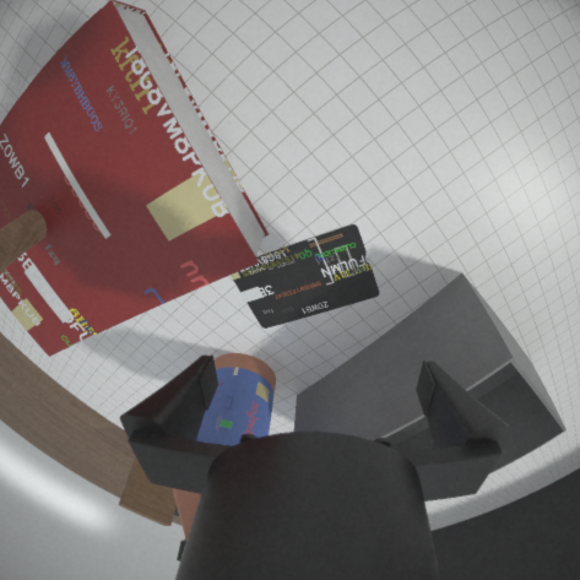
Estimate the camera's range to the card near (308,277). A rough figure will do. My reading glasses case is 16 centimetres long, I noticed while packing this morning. Maybe 20 centimetres.
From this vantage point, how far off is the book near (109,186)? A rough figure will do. About 14 centimetres.
